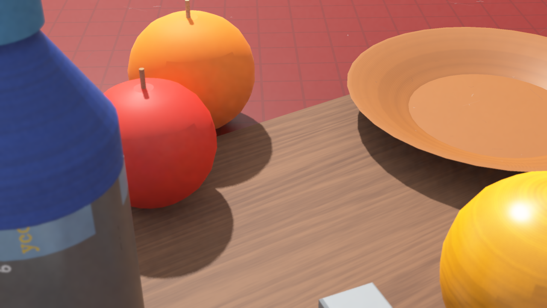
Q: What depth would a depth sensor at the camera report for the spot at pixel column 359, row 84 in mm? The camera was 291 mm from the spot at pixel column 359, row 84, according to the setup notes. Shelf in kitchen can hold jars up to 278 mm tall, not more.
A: 291 mm
